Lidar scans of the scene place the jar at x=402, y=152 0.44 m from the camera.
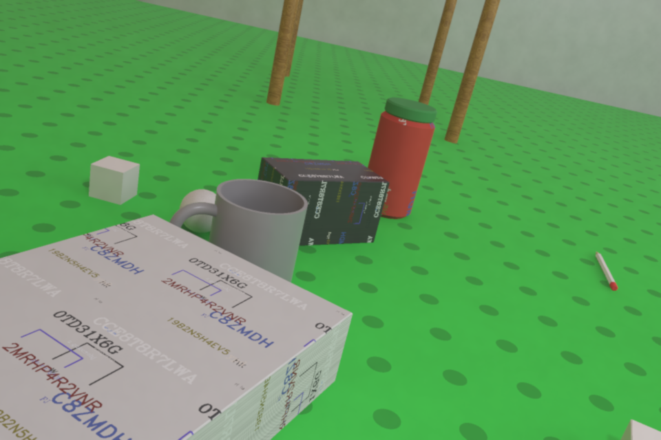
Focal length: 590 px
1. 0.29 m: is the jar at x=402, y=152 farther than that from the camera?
Yes.
